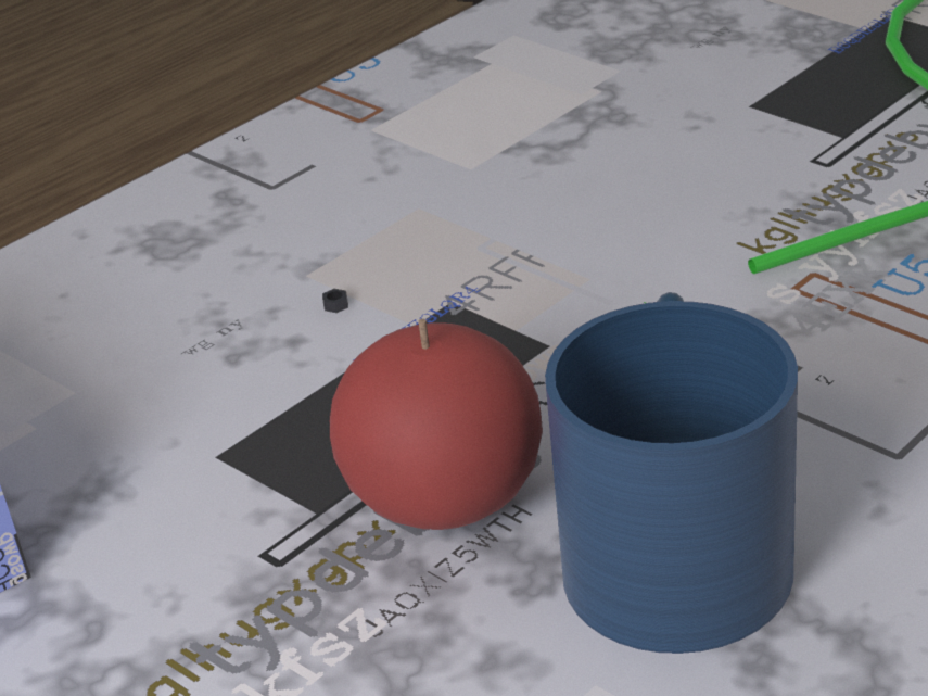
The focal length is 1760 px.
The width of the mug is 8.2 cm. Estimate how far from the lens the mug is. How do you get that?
Physical size ~ 8.2 cm (your figure)
Edge pixels: (554, 472), (795, 472)
Size in the image = 795 - 554 = 241 px
Distance from the camera = focal length * physical size / size in the image = 1760 * 8.2 / 241 = 59.9 cm
